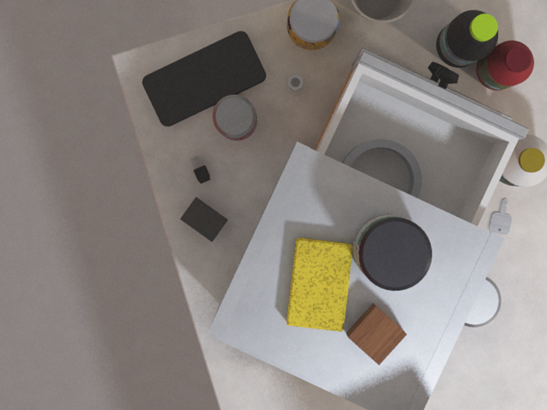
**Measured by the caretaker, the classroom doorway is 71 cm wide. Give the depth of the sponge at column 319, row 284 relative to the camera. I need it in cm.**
153

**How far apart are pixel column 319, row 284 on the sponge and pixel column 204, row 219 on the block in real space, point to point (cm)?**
36

